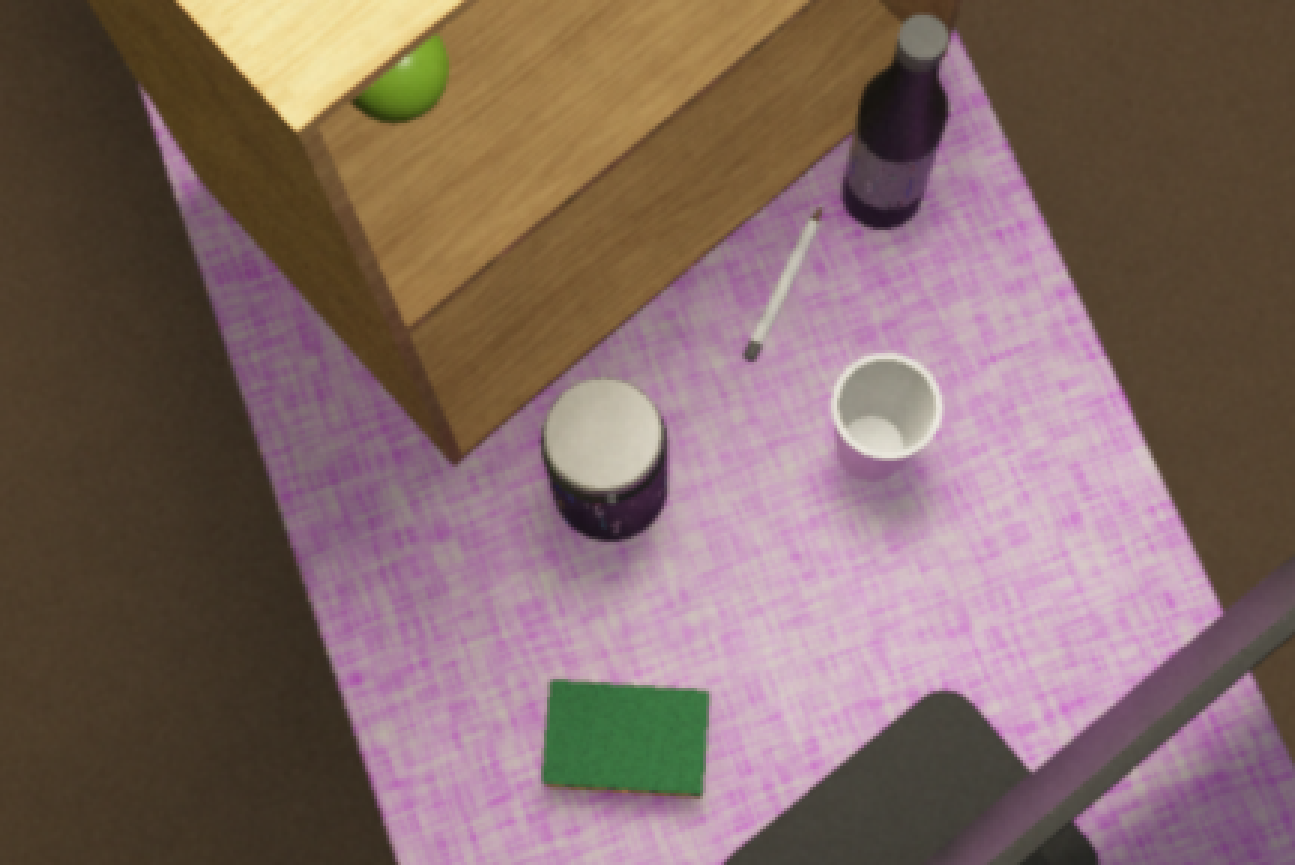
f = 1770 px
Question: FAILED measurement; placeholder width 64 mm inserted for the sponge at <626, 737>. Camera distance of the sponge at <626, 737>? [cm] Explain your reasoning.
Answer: Physical size ~ 7.2 cm
Edge pixels: (621, 793), (629, 685)
Size in the image = sqrt((629 - 621)**2 + (793 - 685)**2) = 108 px
Distance from the camera = focal length * physical size / size in the image = 1770 * 7.2 / 108 = 118.0 cm
